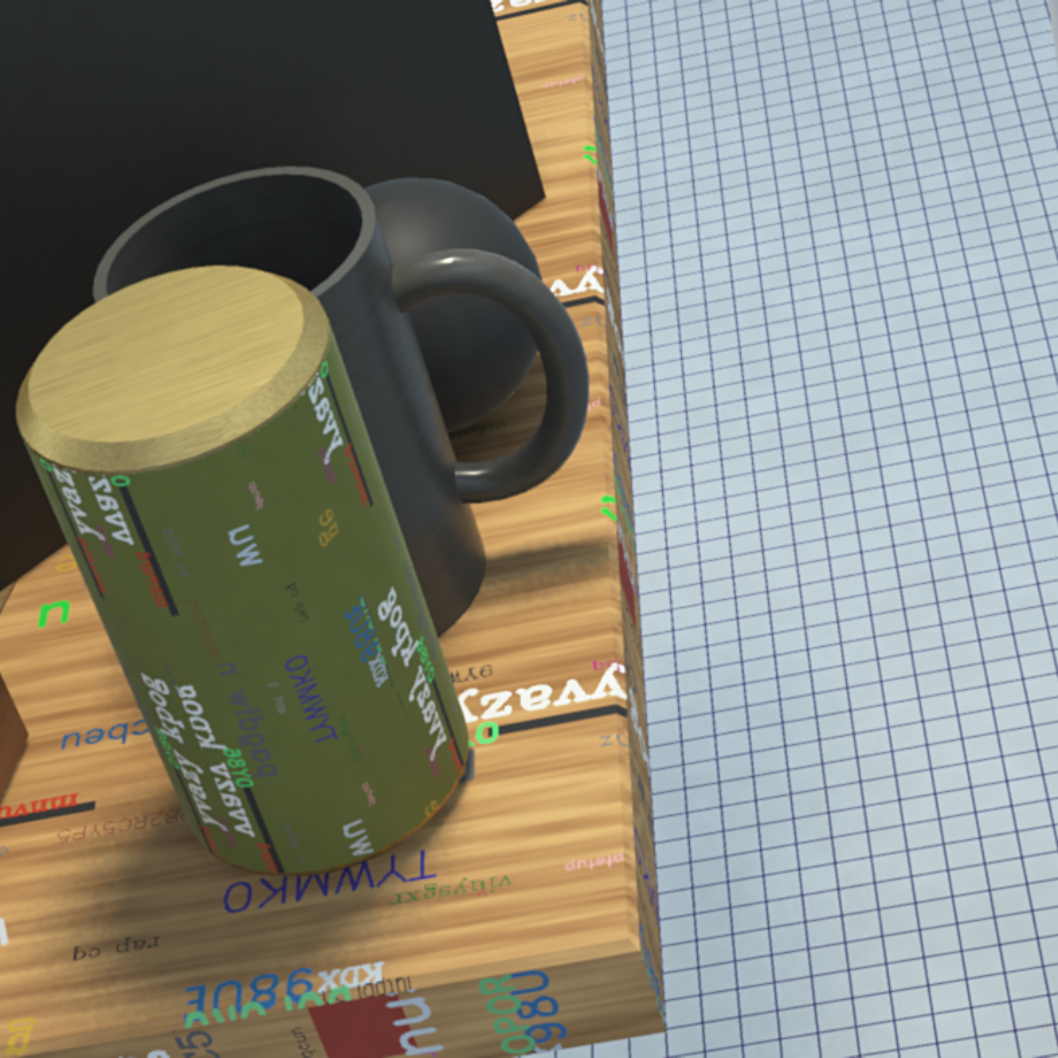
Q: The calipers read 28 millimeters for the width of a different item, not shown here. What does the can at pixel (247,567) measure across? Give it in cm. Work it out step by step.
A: Distance ~ 63.0 cm
Edge pixels: (106, 629), (396, 514)
Span in pixels = sqrt((396 - 106)**2 + (629 - 514)**2) = 312 px
Focal length ~ 3050 px
Real span = distance * span in pixels / focal length = 63.0 * 312 / 3050 = 6.4 cm
